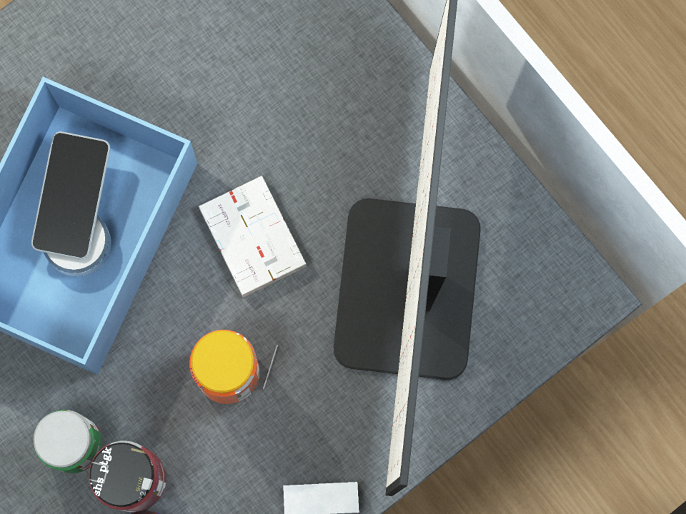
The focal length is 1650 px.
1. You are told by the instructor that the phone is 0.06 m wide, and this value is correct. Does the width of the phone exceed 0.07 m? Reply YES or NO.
NO
